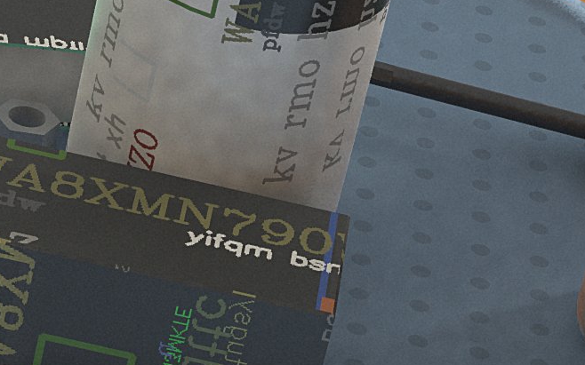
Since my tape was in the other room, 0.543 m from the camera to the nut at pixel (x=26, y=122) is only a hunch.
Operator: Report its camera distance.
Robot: The nut at pixel (x=26, y=122) sits 1.055 m from the camera.
